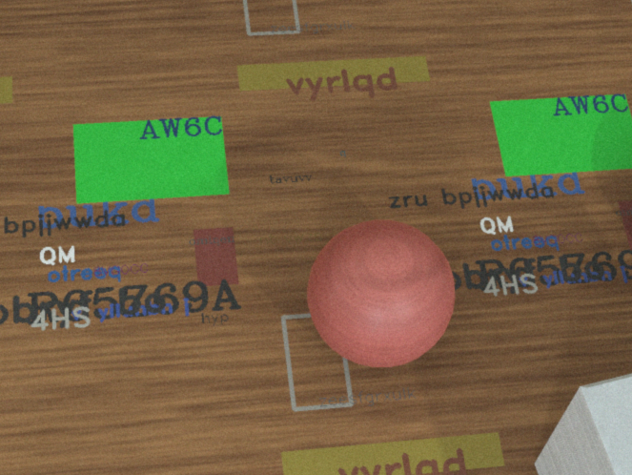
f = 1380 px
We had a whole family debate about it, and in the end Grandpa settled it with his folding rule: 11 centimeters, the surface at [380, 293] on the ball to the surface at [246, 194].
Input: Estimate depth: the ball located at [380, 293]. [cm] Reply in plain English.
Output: The camera is 53.4 centimeters from the ball located at [380, 293].
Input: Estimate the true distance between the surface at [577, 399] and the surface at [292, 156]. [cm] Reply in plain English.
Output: I get 19.4 centimeters.
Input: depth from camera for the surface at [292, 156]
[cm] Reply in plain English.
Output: 63 centimeters from the camera.
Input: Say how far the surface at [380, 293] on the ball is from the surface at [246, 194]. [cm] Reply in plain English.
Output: No need to estimate: it's 11 centimeters.
